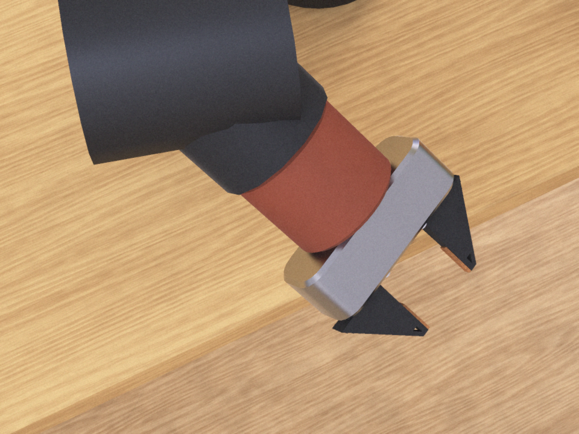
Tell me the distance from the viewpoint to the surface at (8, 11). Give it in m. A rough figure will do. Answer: 0.87 metres.
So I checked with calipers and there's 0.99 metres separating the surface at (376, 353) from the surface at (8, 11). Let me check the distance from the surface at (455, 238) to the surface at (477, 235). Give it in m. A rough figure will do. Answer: 1.17 metres.
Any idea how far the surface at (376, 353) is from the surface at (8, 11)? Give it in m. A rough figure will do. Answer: 0.99 metres.
